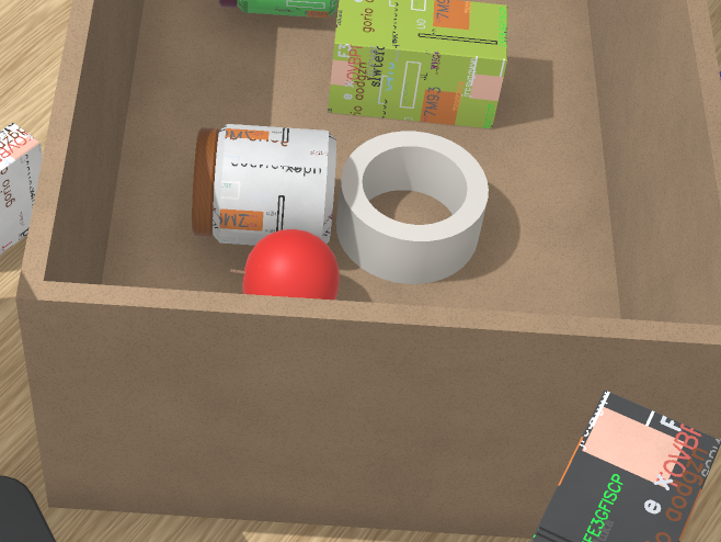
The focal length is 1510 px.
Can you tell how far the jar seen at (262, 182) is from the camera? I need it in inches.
41.1 in

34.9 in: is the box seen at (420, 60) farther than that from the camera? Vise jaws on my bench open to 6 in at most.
Yes

